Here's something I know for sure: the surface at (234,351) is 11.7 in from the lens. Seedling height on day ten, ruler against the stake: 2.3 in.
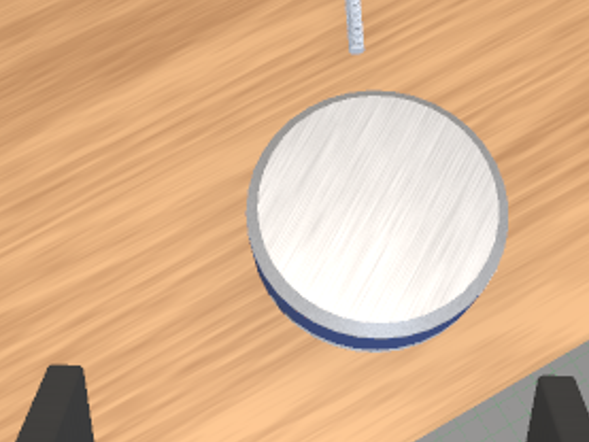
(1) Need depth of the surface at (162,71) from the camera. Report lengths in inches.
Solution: about 13.1 in
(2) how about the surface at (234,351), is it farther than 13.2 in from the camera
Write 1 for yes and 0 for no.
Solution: 0
